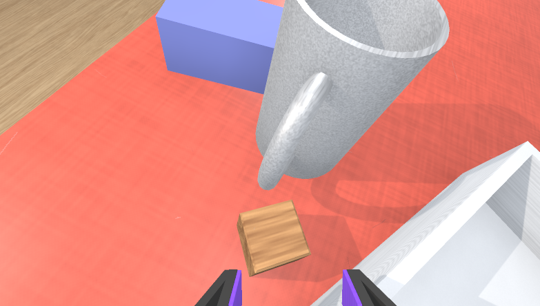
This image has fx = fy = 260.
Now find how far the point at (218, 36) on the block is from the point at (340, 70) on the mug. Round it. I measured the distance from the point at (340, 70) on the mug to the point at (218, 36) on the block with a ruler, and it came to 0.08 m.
0.08 m

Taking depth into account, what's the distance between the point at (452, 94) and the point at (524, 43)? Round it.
about 0.14 m

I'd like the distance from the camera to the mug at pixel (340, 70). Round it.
about 0.07 m

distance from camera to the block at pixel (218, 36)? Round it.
about 0.13 m

